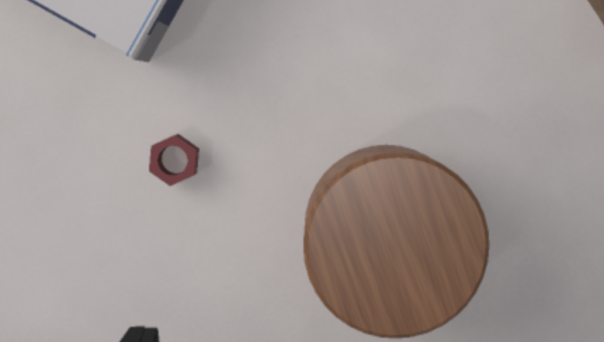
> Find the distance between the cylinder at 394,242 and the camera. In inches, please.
8.2 inches
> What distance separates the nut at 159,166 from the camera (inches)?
9.2 inches
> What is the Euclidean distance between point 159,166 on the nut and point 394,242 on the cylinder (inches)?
2.8 inches
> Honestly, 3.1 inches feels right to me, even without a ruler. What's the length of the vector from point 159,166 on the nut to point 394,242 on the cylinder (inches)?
2.8 inches
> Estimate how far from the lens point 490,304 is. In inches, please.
9.6 inches
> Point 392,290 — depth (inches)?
8.2 inches
